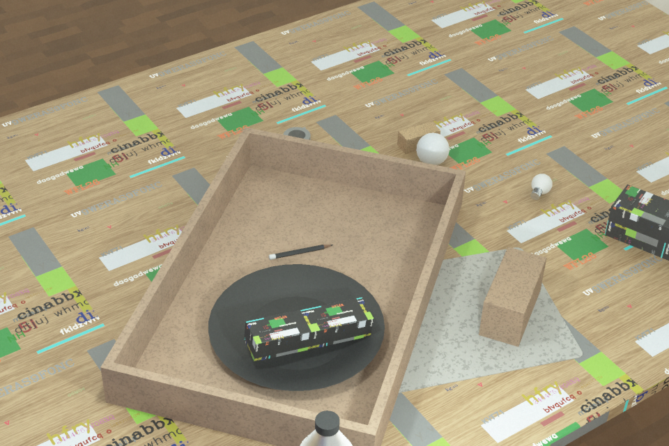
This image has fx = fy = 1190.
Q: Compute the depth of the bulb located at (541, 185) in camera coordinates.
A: 6.8 feet
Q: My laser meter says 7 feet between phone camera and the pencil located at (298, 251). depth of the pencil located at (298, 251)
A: 7 feet
